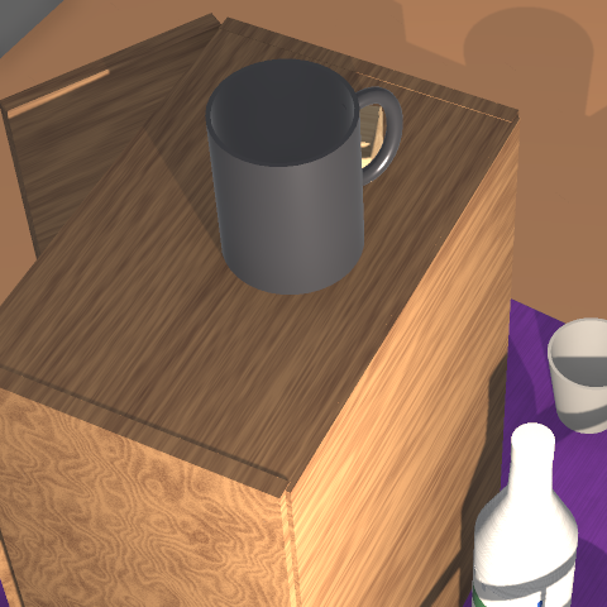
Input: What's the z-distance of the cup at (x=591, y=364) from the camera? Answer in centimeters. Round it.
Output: 168 cm
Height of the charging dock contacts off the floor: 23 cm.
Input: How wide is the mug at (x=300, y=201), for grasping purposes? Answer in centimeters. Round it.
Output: 10 cm
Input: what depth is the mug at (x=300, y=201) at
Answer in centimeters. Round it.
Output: 106 cm
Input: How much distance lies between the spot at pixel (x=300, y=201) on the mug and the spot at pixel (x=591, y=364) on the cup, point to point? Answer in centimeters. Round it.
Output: 67 cm
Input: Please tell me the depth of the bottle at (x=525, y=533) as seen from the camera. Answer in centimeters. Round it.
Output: 134 cm
